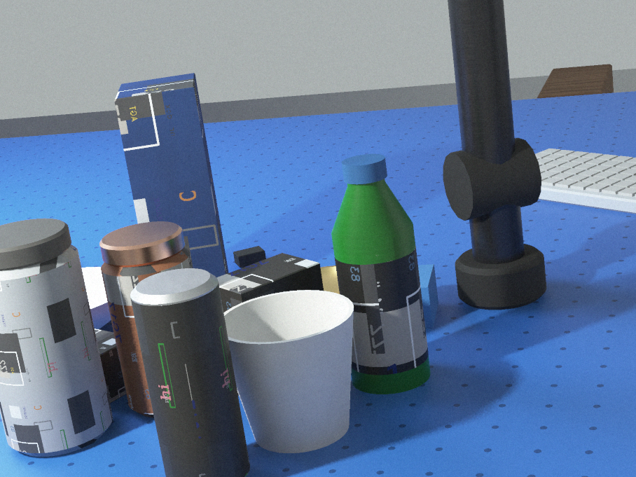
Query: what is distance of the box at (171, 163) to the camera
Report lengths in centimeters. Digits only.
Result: 100.5
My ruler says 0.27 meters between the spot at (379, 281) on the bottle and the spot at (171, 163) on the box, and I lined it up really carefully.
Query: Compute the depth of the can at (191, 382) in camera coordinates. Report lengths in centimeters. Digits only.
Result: 69.8
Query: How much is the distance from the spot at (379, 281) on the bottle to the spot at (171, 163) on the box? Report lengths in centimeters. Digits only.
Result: 27
